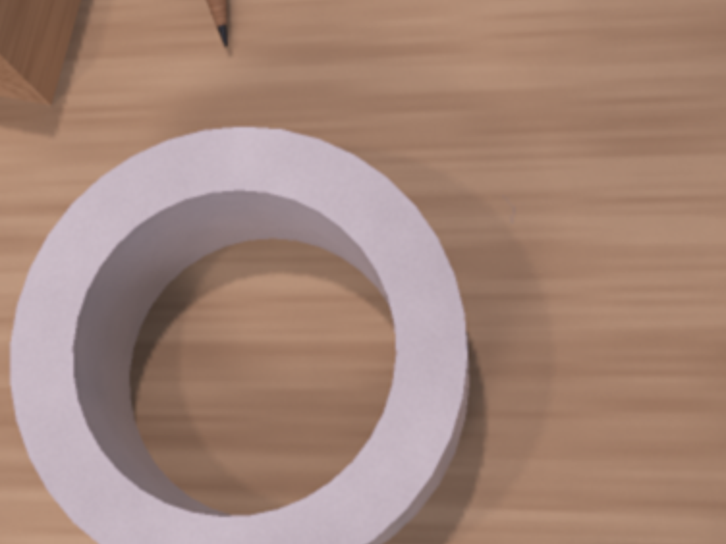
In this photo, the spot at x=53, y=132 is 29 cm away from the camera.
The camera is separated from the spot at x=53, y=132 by 29 cm.
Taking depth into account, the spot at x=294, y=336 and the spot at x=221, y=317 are 1.8 cm apart.
